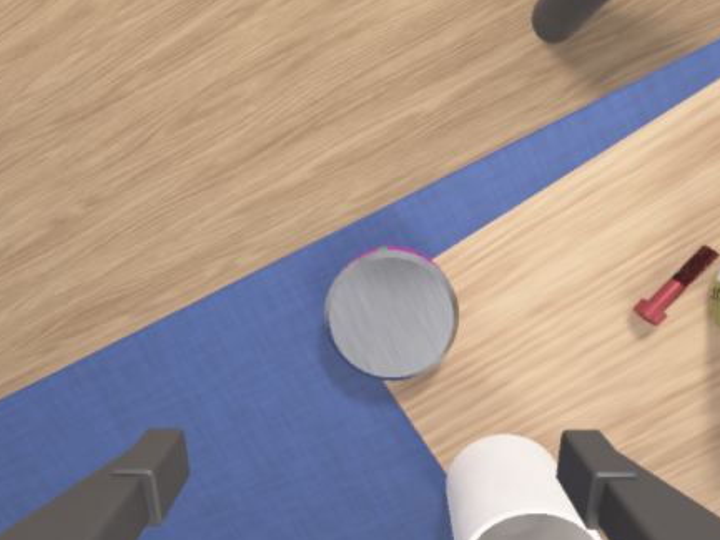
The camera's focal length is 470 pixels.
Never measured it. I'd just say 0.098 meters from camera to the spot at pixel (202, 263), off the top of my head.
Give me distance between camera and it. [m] 1.029 meters
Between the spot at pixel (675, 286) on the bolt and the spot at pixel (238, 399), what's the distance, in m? 0.306 meters
